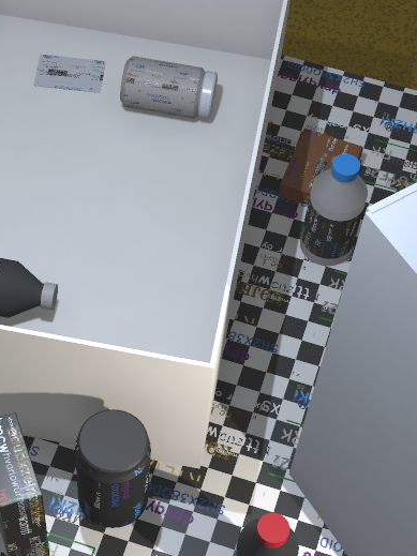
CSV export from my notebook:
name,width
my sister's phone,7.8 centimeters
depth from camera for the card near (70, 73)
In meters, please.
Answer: About 1.63m
